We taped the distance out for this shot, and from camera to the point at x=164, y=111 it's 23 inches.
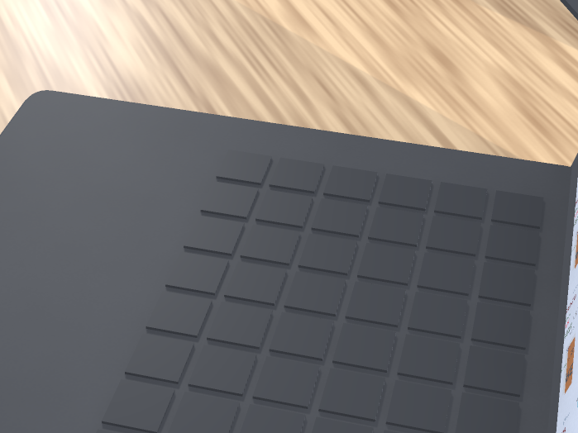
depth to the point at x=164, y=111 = 23 inches
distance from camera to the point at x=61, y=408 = 17.2 inches
